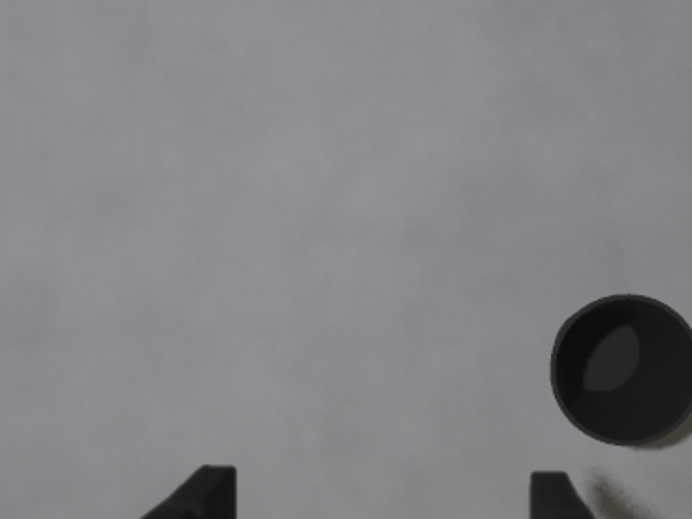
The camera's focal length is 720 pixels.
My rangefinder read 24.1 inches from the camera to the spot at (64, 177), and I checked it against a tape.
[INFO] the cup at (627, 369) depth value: 21 inches
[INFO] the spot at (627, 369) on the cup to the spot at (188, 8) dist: 17.5 inches
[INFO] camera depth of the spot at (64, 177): 24.1 inches
